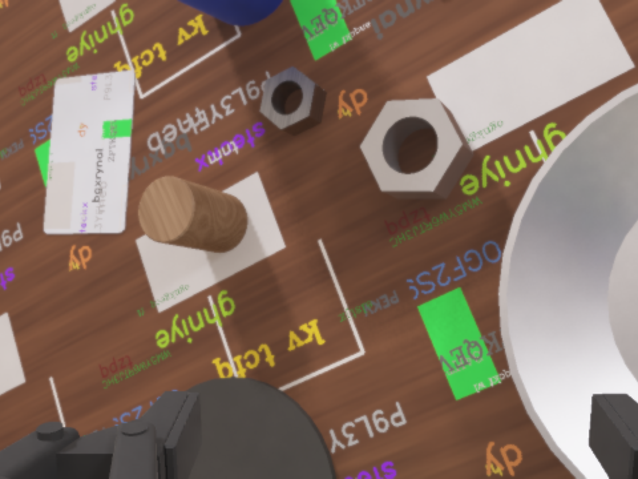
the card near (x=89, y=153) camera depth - 16.2 inches.
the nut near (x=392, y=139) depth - 12.9 inches.
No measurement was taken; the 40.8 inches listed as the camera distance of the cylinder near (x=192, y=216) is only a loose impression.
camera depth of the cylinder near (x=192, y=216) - 12.8 inches.
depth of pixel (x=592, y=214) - 11.4 inches.
